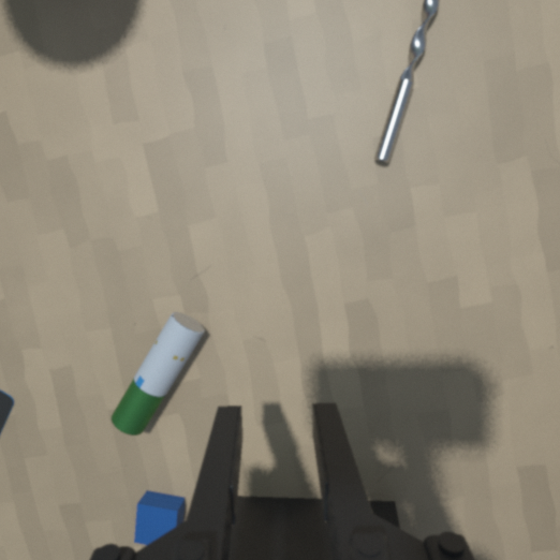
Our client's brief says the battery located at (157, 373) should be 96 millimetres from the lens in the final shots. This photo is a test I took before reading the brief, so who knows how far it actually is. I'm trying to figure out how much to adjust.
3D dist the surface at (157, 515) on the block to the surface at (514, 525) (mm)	141
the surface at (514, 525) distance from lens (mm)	183
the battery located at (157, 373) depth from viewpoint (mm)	179
